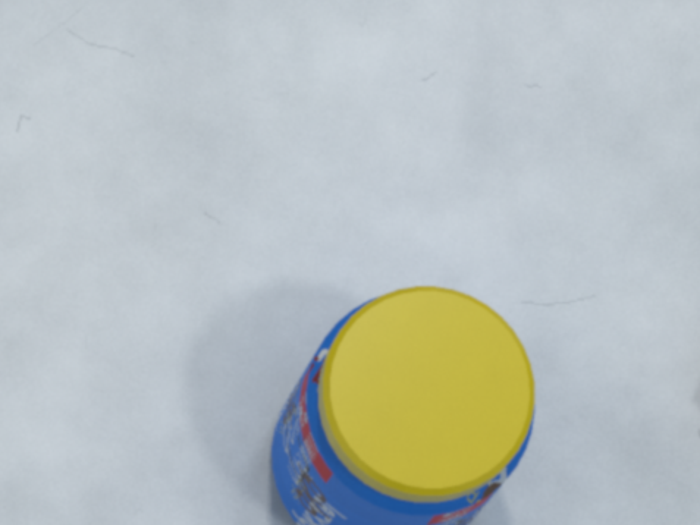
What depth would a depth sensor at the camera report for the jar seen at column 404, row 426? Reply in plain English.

That's 181 centimetres.

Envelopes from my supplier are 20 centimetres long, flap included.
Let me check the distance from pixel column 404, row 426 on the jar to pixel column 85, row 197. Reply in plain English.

Straight line: 17 centimetres.

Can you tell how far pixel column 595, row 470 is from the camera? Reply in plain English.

Looks like 193 centimetres.

